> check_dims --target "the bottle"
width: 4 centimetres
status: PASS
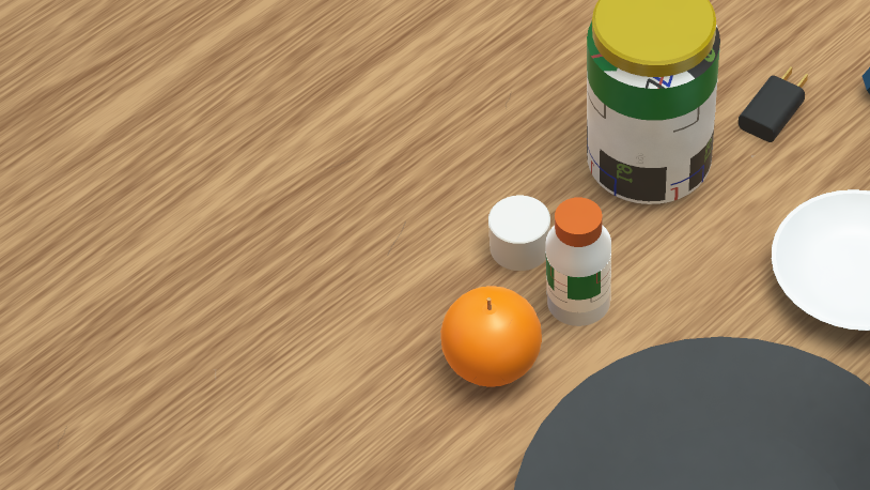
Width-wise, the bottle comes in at 4 centimetres.
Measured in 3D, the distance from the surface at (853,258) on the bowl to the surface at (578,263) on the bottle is 20 centimetres.
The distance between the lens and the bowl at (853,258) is 142 centimetres.
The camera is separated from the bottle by 133 centimetres.
